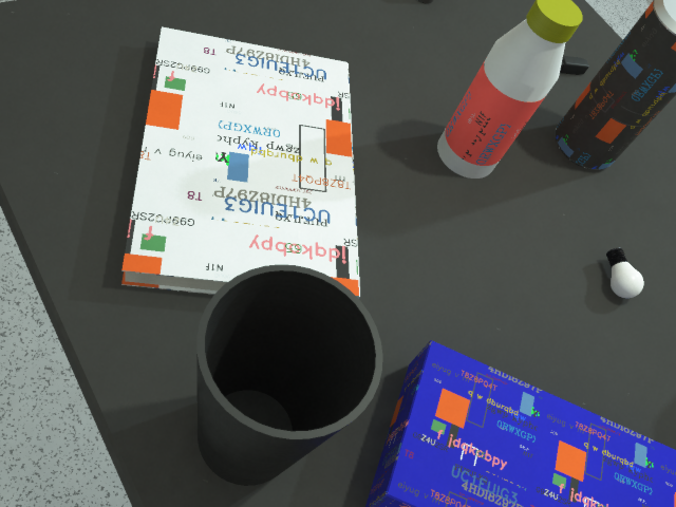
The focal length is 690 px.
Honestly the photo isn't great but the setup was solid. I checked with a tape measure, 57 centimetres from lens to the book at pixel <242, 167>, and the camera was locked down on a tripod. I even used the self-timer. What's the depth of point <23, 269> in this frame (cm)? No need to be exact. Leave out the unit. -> 140
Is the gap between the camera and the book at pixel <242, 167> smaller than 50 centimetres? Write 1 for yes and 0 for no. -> 0
